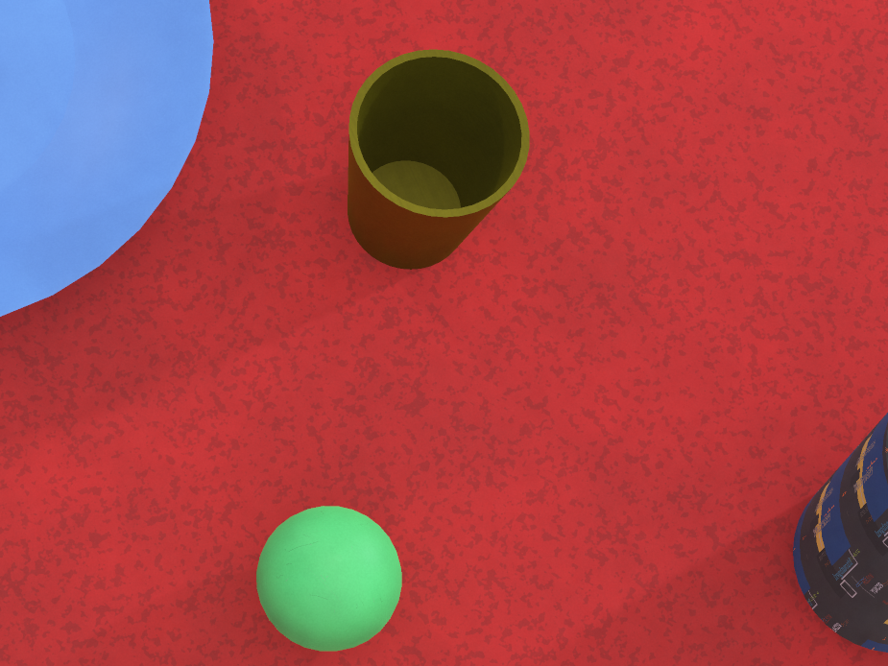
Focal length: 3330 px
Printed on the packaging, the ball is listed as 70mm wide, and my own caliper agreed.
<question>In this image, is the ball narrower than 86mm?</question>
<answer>Yep.</answer>
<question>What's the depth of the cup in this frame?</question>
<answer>1752mm.</answer>
